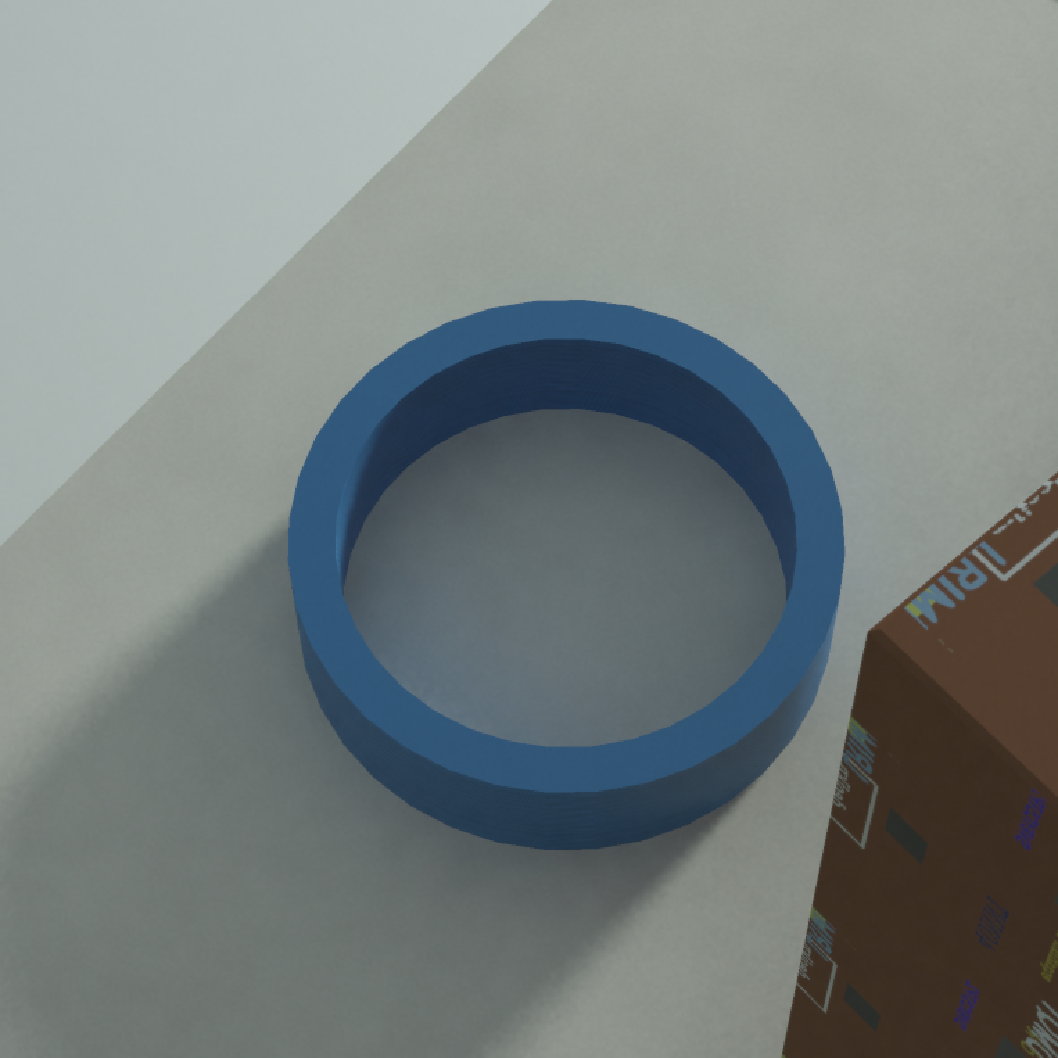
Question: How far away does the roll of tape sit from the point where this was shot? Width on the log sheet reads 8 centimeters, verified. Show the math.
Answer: Actual span: about 8.0 cm (your figure)
Opposite edges: (290, 574), (842, 574)
Span in the image = 842 - 290 = 552 px
Focal length: about 3210 px
Distance from the camera = focal length * actual span / span in the image = 3210 * 8.0 / 552 = 46.5 cm
